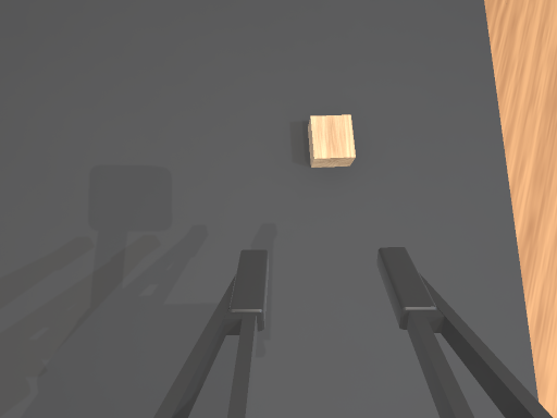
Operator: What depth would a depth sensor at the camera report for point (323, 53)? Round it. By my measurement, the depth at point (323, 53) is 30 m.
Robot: That 30 m doesn't fit this picture. I'd estimate 30 cm.
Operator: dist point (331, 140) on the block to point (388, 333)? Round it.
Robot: Approx. 14 cm.
